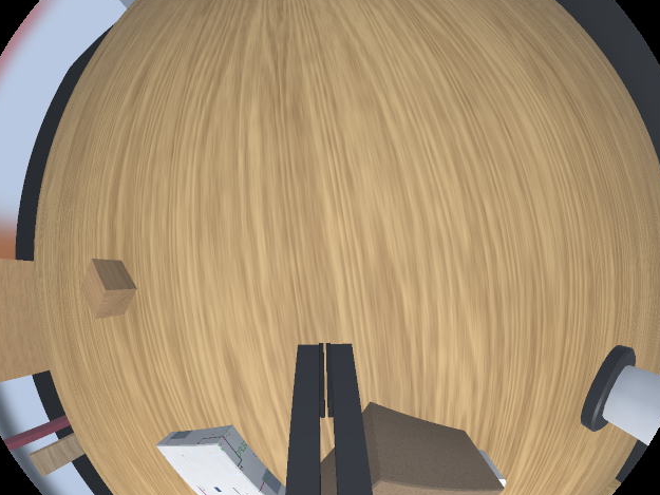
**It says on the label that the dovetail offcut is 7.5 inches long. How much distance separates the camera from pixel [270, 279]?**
approximately 4.7 inches

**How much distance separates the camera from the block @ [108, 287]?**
approximately 3.9 inches

